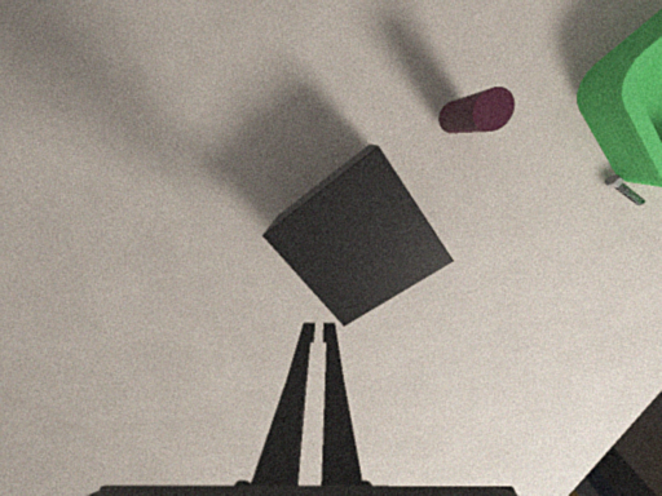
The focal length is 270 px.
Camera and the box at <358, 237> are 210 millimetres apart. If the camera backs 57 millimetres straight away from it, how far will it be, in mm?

267

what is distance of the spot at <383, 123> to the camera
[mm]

235

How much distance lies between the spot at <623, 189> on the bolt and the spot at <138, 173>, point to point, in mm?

448

